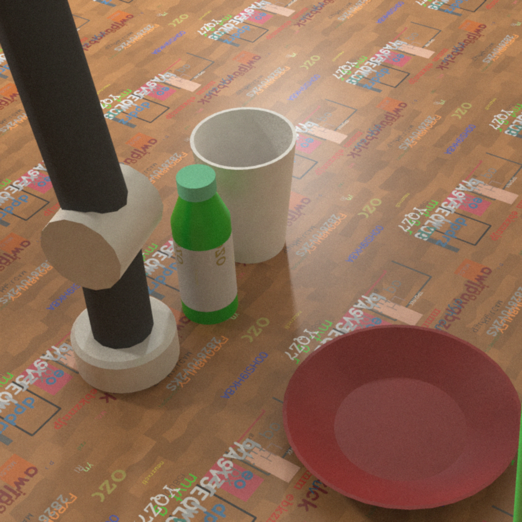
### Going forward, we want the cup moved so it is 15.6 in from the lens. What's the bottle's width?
roughly 1.8 in

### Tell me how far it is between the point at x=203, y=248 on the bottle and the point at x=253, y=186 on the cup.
roughly 2.9 in

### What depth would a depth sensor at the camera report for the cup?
roughly 34.2 in

